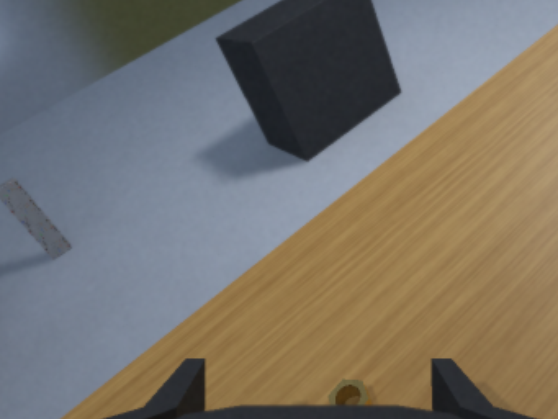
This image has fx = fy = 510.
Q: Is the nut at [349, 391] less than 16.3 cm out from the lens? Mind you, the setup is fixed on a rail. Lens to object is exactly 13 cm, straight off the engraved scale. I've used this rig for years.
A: Yes.
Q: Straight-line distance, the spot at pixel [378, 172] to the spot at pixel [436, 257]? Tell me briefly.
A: Straight line: 5.6 cm.
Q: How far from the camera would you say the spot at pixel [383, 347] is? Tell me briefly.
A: 13.8 cm from the camera.
